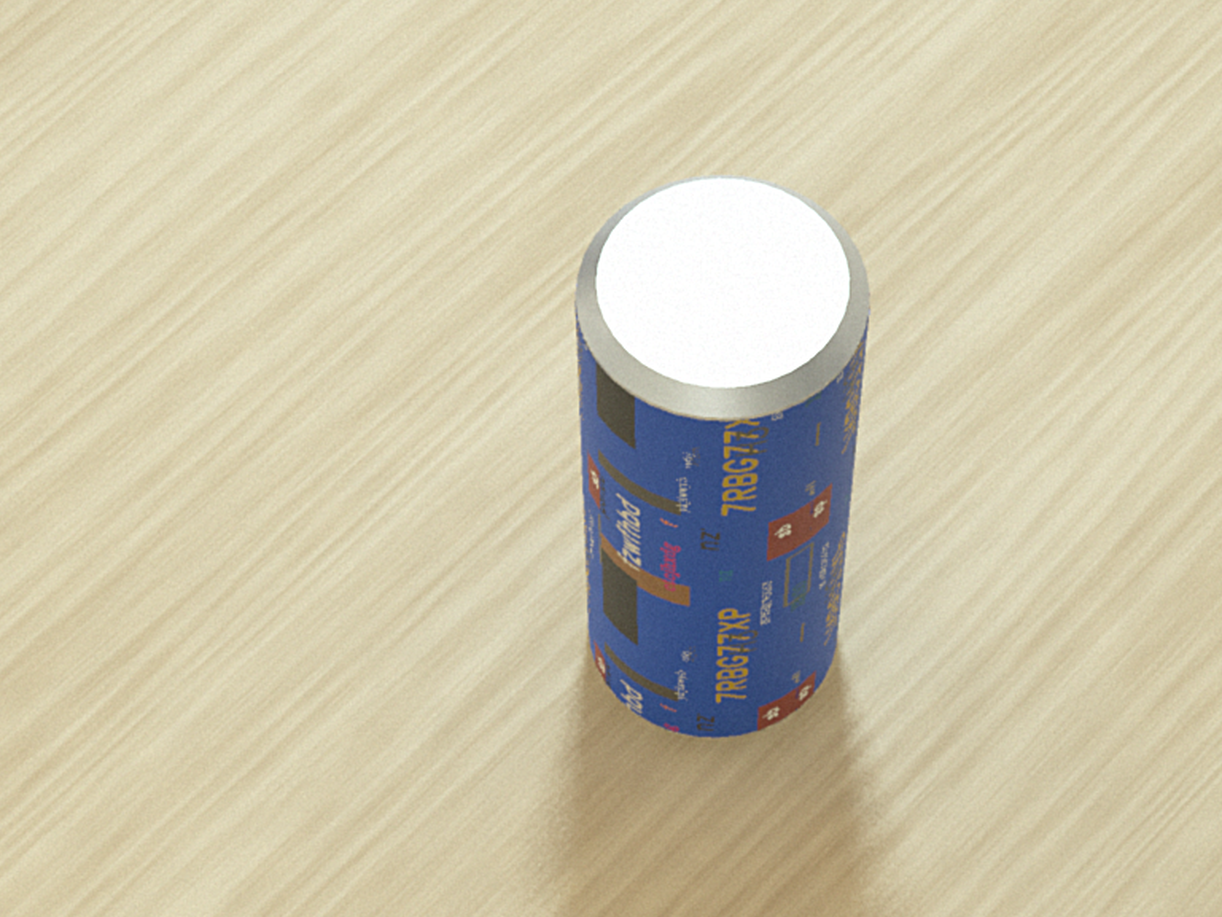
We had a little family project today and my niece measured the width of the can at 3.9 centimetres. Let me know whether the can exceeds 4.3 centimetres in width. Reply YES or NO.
NO
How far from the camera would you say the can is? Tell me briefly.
Measured from the camera, the can is 44.2 centimetres away.
